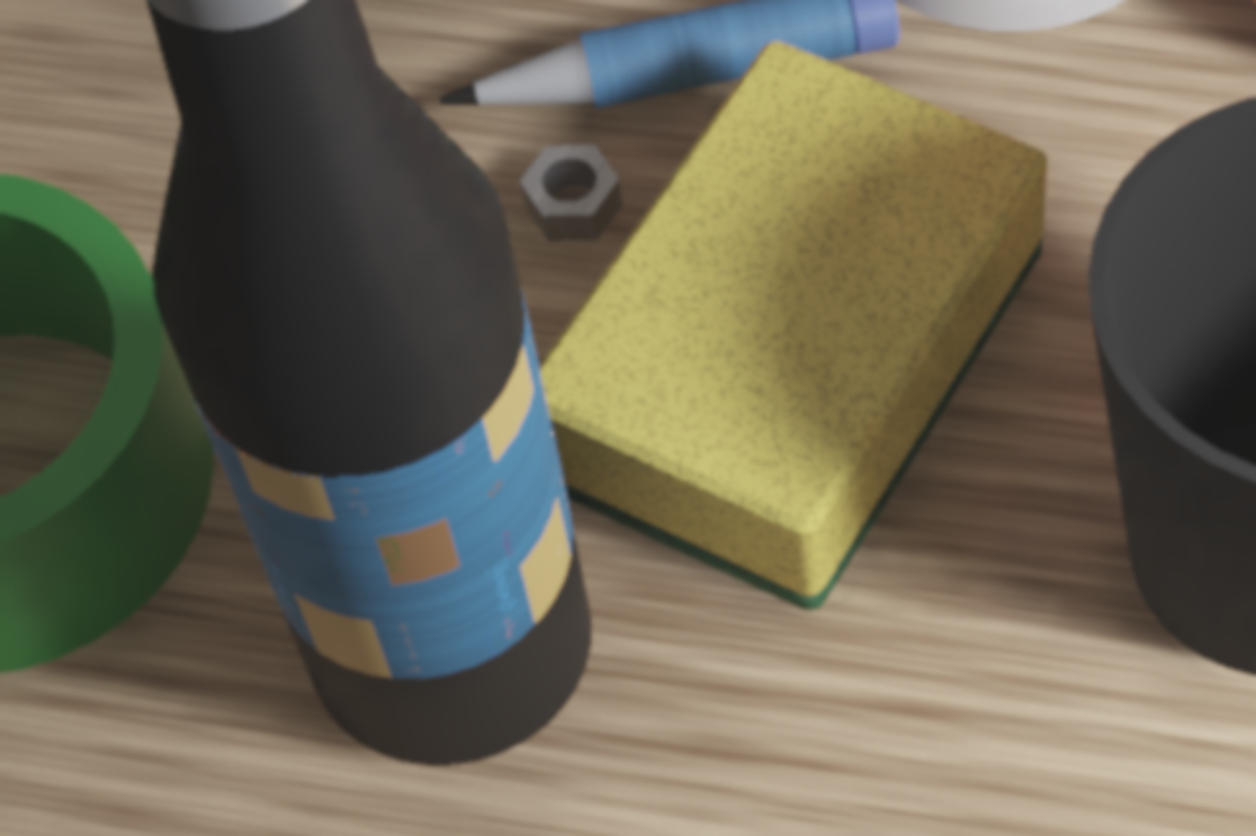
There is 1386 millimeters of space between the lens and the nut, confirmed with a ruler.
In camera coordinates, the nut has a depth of 1386 millimeters.
